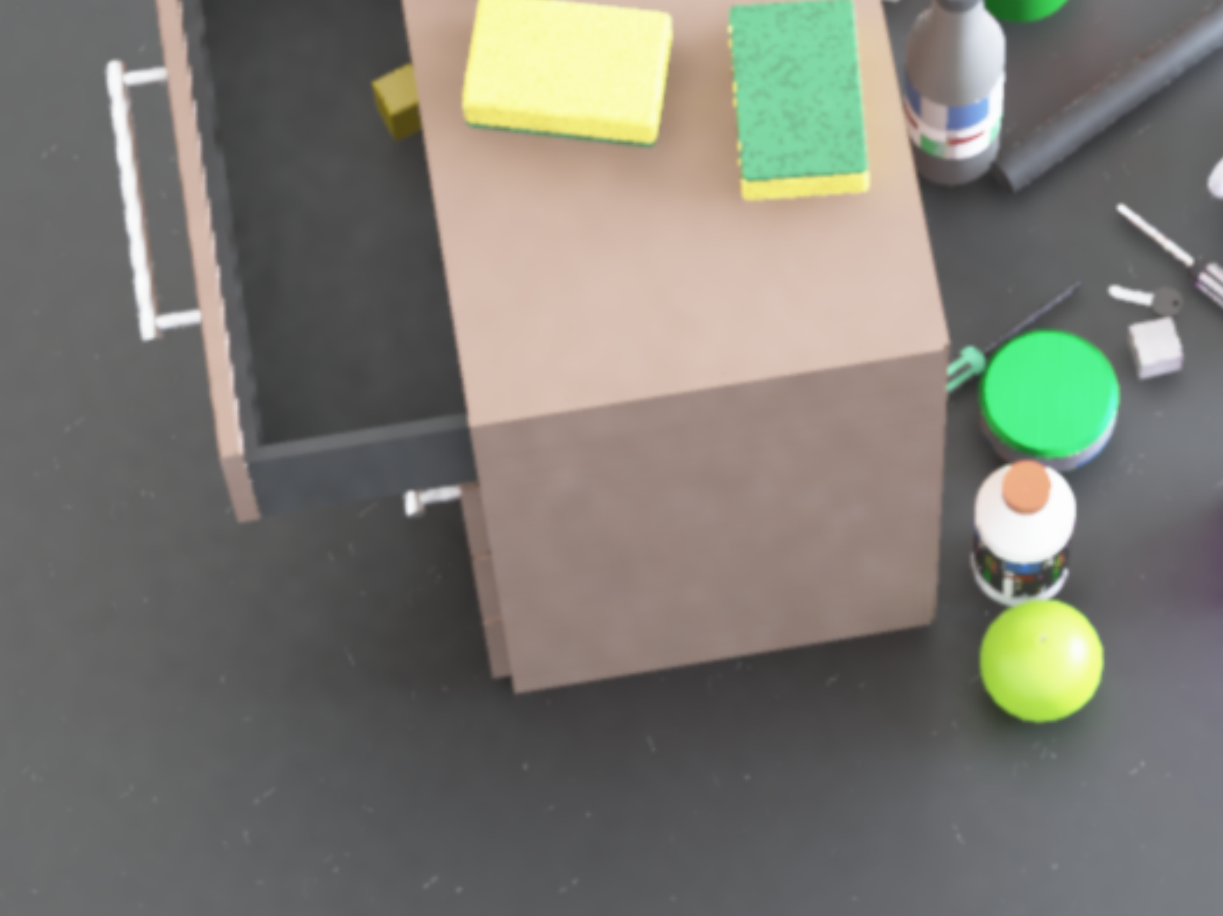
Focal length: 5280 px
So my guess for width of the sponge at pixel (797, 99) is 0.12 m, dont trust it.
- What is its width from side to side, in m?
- 0.07 m
